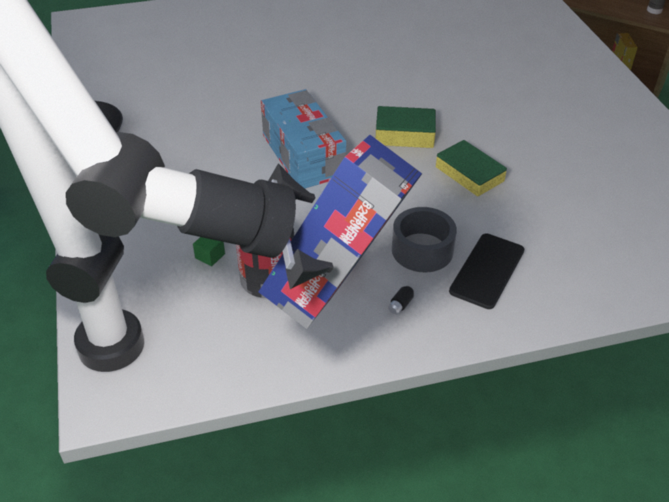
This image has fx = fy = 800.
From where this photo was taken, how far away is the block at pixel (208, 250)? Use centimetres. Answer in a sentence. Relative to the camera, the block at pixel (208, 250) sits at a depth of 120.4 cm.
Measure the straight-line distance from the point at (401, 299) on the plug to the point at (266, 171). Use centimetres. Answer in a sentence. Measured point to point, the point at (401, 299) on the plug and the point at (266, 171) are 38.5 cm apart.
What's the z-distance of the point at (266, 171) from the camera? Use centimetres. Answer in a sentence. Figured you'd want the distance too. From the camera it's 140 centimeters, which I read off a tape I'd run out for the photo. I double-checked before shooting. In camera coordinates, the point at (266, 171) has a depth of 140 cm.
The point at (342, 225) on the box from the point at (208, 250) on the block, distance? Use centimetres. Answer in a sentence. Measured in 3D, the distance from the point at (342, 225) on the box to the point at (208, 250) on the block is 42.8 cm.
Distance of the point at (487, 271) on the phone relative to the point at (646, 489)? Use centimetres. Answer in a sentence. A straight line from the point at (487, 271) on the phone to the point at (646, 489) would be 80.6 cm long.
